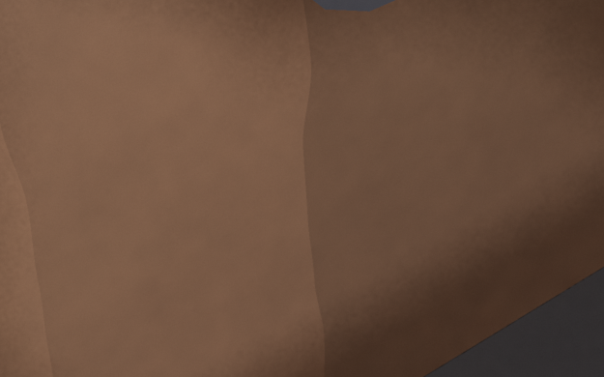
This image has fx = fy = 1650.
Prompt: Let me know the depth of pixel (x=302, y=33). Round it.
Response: 92 centimeters

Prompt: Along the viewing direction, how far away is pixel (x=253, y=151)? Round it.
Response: 94 centimeters

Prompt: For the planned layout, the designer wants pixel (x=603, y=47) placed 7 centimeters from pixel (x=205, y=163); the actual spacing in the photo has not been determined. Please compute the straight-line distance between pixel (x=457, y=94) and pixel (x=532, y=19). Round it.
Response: 7 centimeters

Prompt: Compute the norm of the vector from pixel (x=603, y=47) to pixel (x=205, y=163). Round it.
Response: 32 centimeters

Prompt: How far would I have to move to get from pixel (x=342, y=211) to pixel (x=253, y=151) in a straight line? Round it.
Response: 10 centimeters

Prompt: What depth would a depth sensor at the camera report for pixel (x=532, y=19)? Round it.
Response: 104 centimeters

